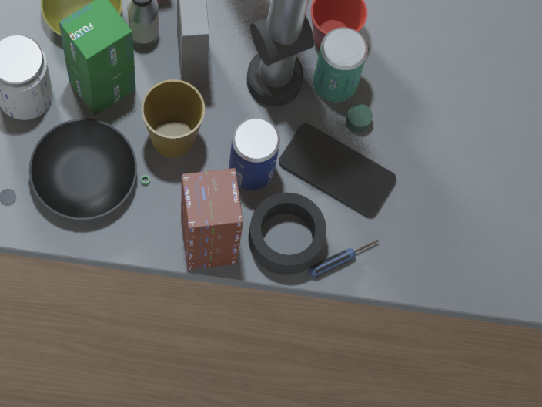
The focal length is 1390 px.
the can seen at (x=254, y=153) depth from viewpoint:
1.89 metres
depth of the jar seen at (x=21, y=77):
1.89 metres
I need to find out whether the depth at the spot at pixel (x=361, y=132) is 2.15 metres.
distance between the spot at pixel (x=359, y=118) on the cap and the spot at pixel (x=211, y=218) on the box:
0.34 metres
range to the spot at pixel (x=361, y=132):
2.04 metres
